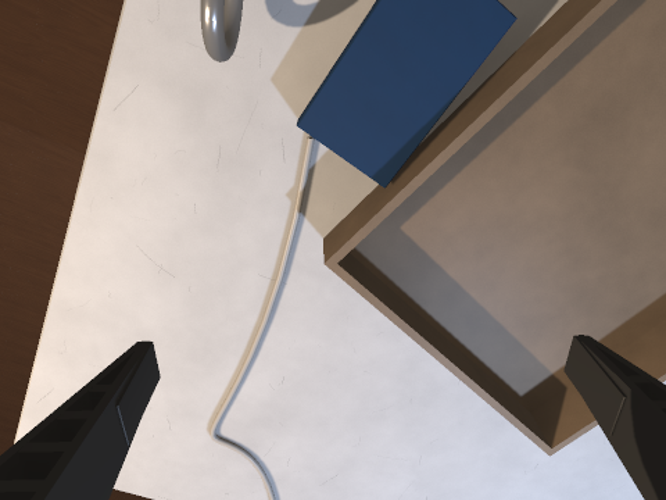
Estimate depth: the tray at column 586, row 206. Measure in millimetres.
315 mm
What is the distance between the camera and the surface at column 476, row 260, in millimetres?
330 mm
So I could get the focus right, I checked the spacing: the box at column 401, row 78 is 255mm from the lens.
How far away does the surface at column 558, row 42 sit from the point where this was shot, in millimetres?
236 mm
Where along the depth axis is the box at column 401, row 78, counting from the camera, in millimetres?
255 mm
